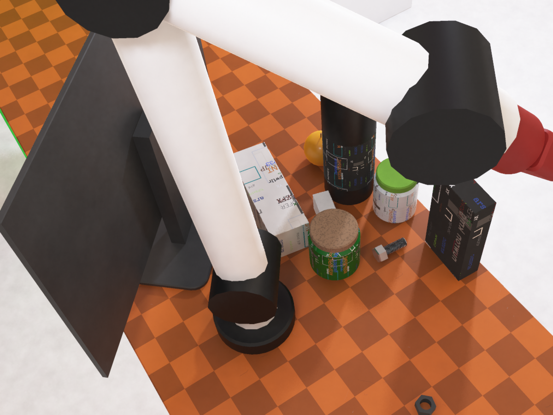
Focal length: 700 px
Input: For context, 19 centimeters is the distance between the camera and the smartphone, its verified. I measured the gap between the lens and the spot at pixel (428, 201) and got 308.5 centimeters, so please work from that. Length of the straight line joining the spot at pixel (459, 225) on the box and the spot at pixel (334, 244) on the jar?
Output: The vector from the spot at pixel (459, 225) on the box to the spot at pixel (334, 244) on the jar has a length of 25 centimeters.
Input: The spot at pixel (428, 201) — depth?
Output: The camera depth at the spot at pixel (428, 201) is 308.5 centimeters.
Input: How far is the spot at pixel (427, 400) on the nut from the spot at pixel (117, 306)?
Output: The 3D distance between the spot at pixel (427, 400) on the nut and the spot at pixel (117, 306) comes to 61.6 centimeters.
